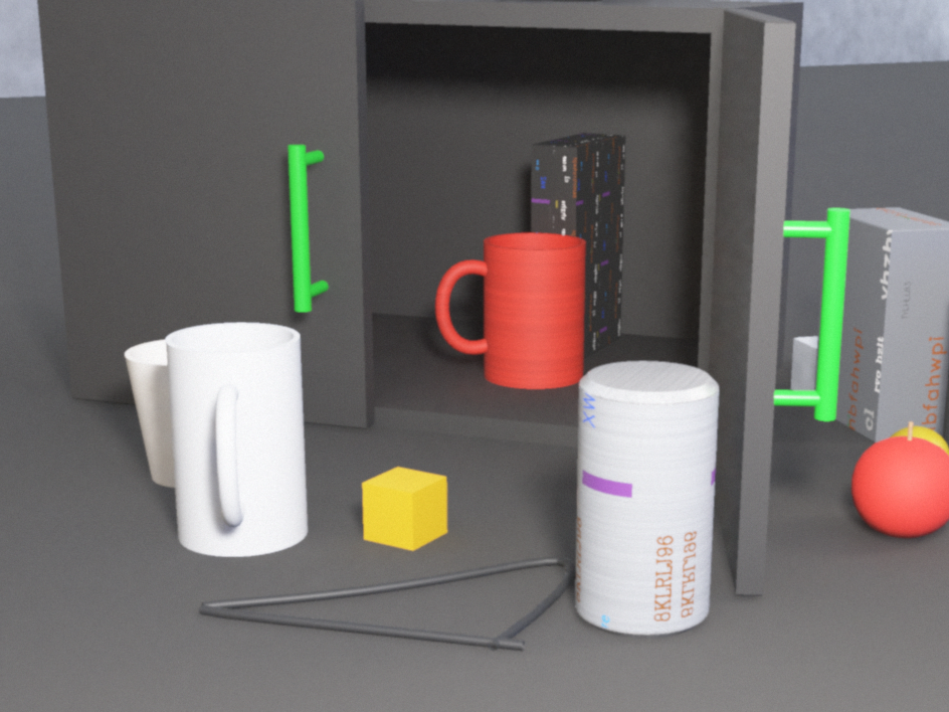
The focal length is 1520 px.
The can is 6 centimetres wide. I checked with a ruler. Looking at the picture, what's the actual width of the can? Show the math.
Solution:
Physical size = 6.0 cm, as given
Answer: 6.0 cm
